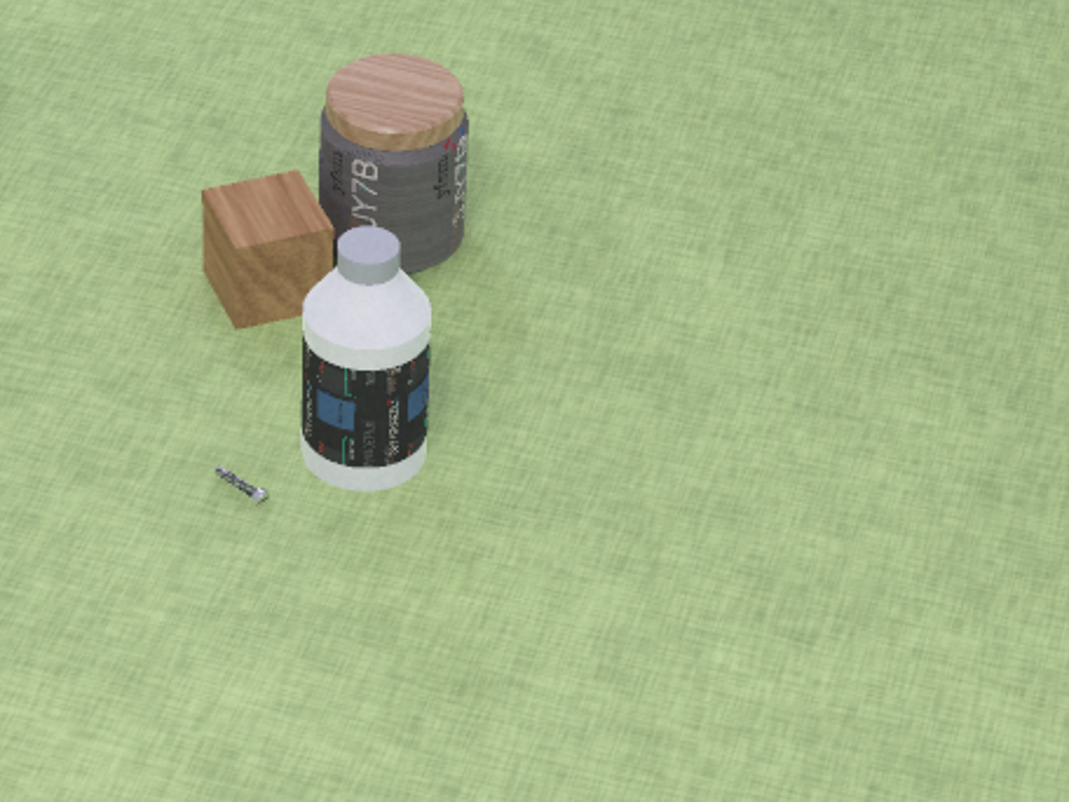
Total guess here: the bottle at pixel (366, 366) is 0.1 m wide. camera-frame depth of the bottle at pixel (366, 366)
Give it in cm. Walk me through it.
Real size ≈ 6.0 cm
Edge pixels: (303, 358), (427, 358)
Apparent size = 427 - 303 = 124 px
Focal length ≈ 3910 px
Distance from the camera = focal length × real size / apparent size = 3910 × 6.0 / 124 = 189.2 cm
